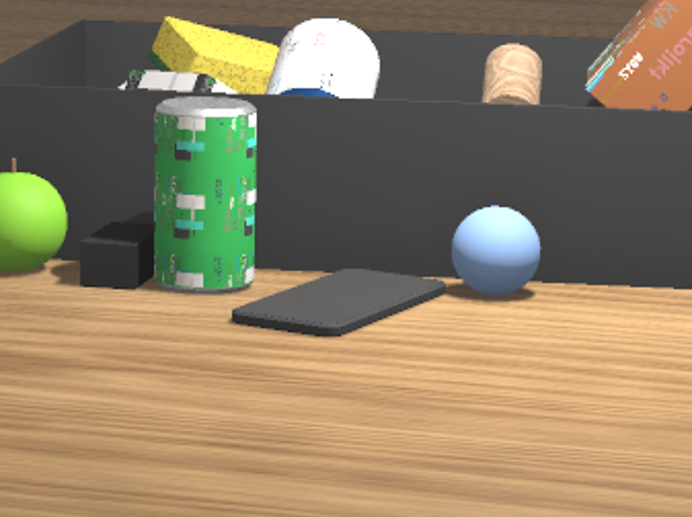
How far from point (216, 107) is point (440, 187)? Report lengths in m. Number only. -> 0.17
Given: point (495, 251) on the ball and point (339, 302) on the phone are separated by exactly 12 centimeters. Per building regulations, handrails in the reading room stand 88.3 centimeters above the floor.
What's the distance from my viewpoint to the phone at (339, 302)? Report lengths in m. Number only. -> 1.77
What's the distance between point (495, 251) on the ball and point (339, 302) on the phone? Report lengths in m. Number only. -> 0.12
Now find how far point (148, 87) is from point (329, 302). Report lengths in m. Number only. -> 0.32
